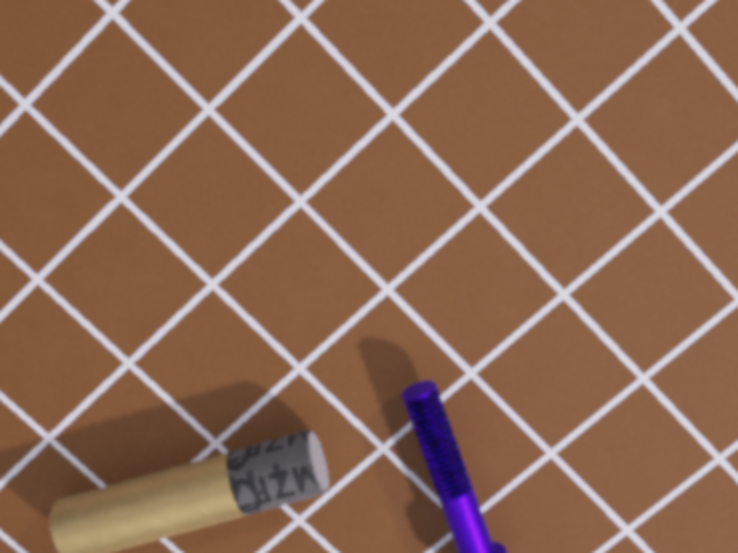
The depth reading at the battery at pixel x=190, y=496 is 0.179 m.
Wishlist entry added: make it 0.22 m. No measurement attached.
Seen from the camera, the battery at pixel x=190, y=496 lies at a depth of 0.179 m.
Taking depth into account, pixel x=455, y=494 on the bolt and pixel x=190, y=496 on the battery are 0.042 m apart.
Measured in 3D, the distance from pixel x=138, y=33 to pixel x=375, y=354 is 0.061 m.
